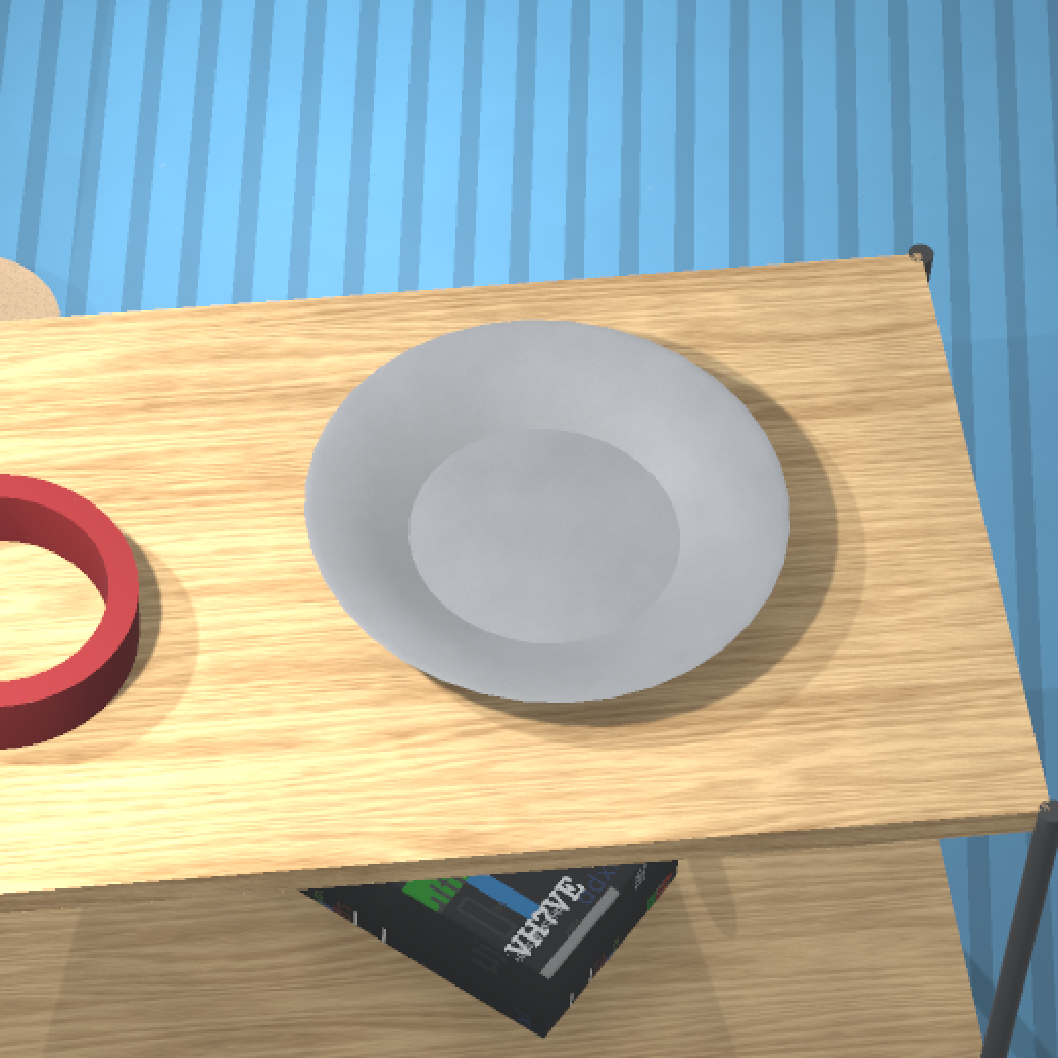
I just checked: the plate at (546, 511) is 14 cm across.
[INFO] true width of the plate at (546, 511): 14 cm.
